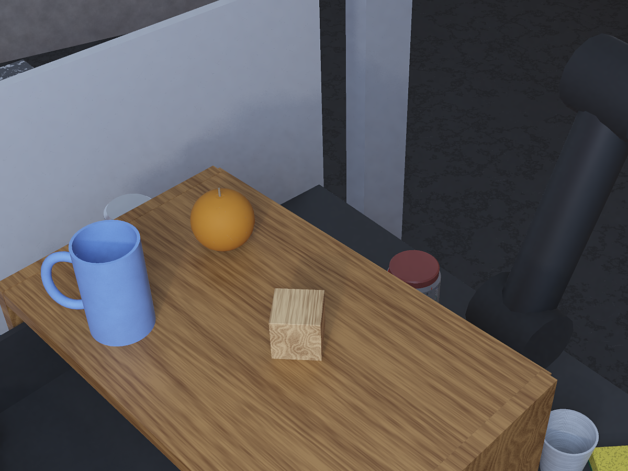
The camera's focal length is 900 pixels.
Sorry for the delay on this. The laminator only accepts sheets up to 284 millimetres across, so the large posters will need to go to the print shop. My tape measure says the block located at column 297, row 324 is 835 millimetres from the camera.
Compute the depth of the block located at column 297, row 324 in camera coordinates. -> No need to estimate: it's 835 millimetres.
